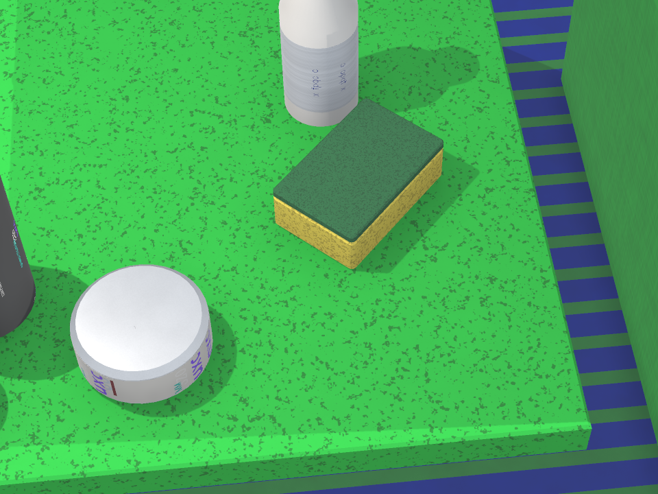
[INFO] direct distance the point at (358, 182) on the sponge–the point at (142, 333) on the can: 174 millimeters
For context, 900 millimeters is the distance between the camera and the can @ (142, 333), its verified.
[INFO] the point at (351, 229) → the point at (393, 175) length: 54 millimeters
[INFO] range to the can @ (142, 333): 900 millimeters
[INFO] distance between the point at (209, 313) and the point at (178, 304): 43 millimeters
